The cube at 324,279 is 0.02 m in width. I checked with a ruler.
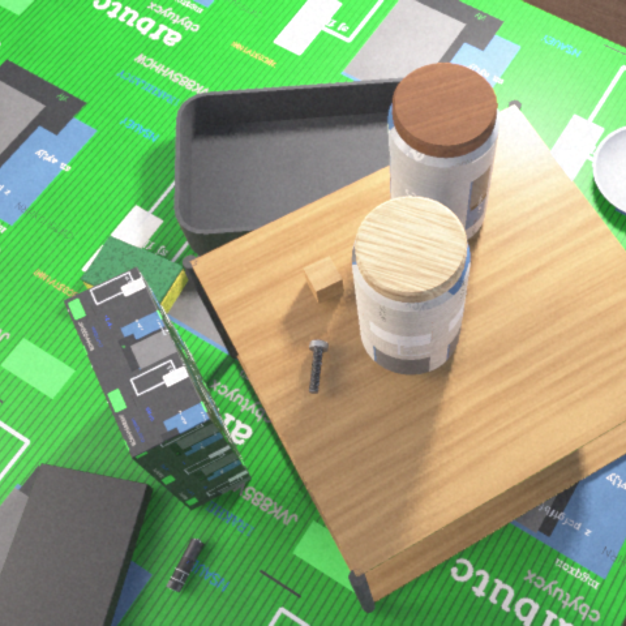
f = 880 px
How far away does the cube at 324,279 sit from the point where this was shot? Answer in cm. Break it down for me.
True size = 2.0 cm, as given
Opposite edges: (310, 286), (338, 272)
Size in the image = √((338 − 310)² + (286 − 272)²) = 31 px
Distance = focal length × true size ÷ size in the image = 880 × 2.0 ÷ 31 = 56.8 cm
